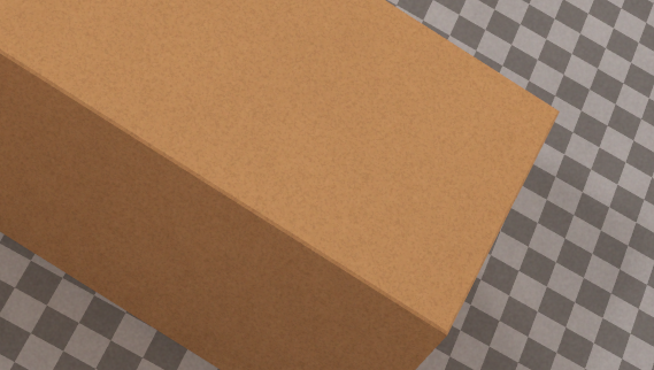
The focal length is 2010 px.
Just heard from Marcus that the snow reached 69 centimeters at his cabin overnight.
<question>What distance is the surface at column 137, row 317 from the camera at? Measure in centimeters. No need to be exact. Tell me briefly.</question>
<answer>About 68 centimeters.</answer>
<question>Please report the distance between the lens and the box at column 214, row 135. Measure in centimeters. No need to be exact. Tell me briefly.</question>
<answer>I'd say 62 centimeters.</answer>
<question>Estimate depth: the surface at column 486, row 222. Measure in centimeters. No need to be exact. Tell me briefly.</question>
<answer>It's roughly 64 centimeters from the lens.</answer>
